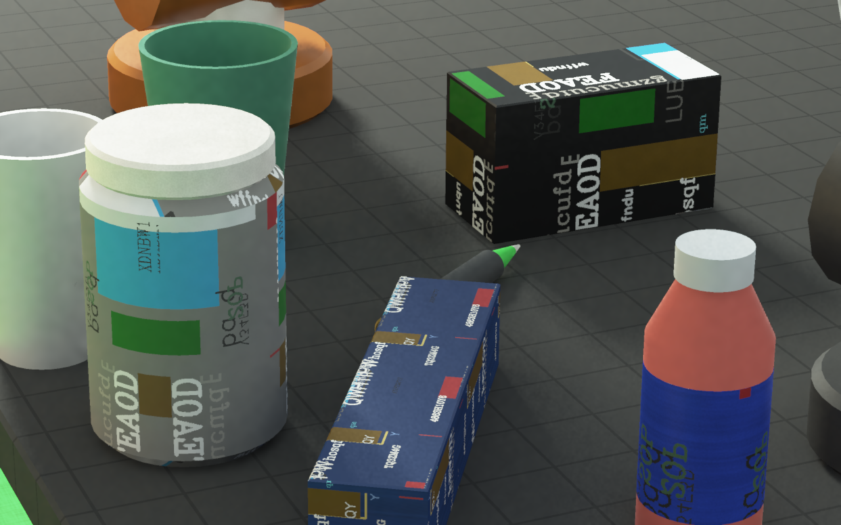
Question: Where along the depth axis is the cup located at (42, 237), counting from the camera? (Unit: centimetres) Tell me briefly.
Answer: 102.6 centimeters.

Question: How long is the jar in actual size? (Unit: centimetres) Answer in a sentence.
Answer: I'd say 15.1 centimeters.

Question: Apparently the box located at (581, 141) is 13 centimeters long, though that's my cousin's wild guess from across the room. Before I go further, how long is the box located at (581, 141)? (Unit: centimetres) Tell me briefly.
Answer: 14.3 centimeters or so.

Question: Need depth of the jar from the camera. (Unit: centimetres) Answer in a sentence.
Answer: It's roughly 93.4 centimeters from the lens.

